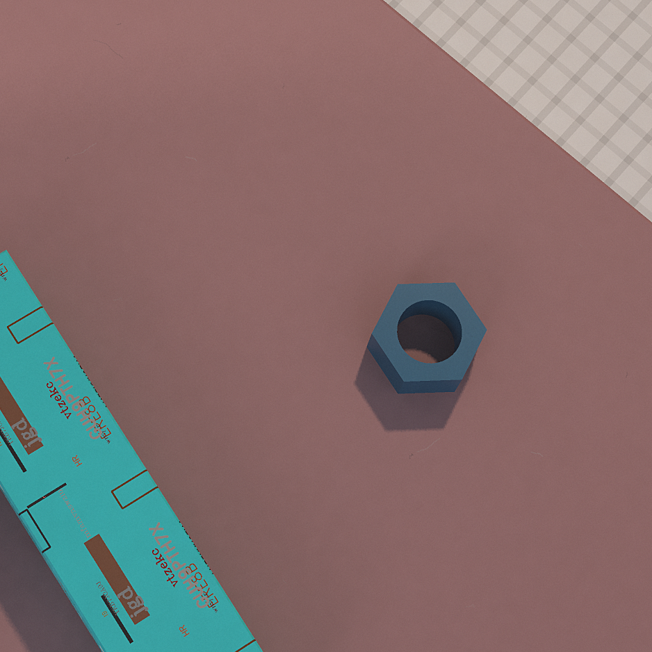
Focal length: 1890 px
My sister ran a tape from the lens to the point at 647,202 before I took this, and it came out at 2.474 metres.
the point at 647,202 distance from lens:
2.474 metres
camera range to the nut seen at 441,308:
1.013 metres
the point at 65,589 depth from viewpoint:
0.932 metres
